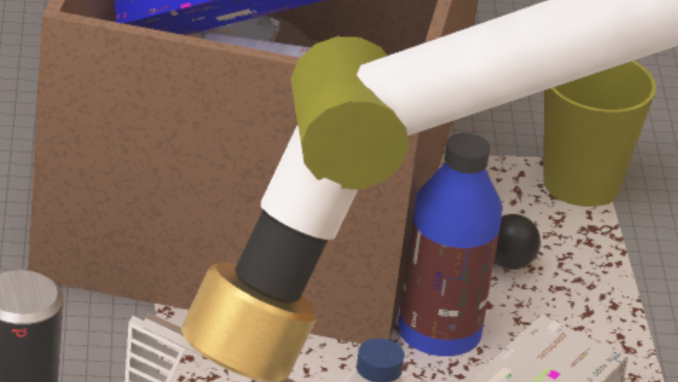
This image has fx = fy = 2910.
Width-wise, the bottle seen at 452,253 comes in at 6 cm.
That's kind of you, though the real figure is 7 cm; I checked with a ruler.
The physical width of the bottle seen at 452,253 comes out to 7 cm.
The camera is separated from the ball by 251 cm.
